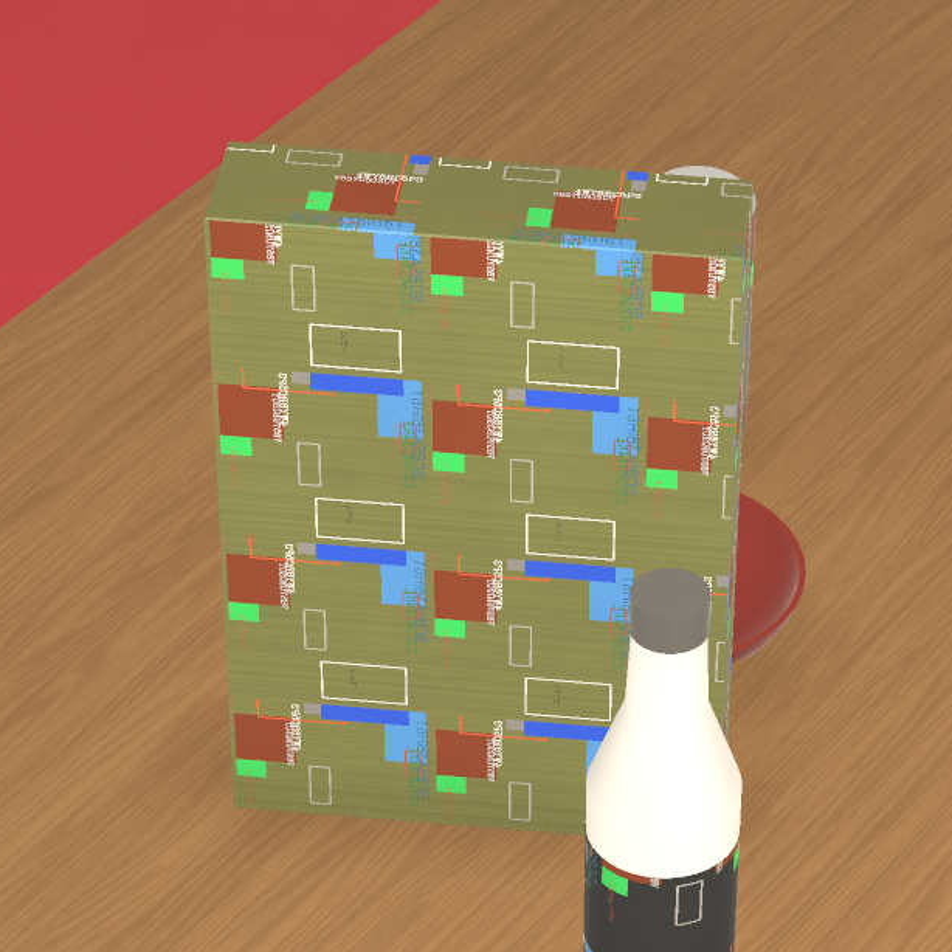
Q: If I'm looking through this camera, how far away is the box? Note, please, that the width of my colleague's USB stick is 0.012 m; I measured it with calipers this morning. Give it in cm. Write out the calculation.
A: True size: about 21.0 cm
Edges: (218, 479), (738, 503)
Apparent size = sqrt((738 - 218)^2 + (503 - 479)^2) = 521 px
Focal length: about 4340 px
Depth = focal length * true size / apparent size = 4340 * 21.0 / 521 = 174.9 cm
